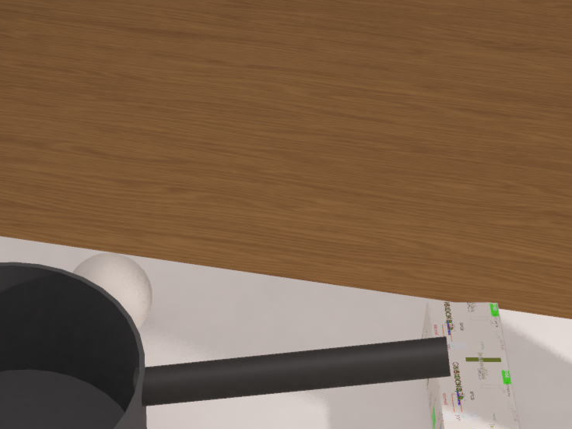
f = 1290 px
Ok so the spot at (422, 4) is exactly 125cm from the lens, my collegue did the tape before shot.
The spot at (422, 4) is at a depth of 125cm.
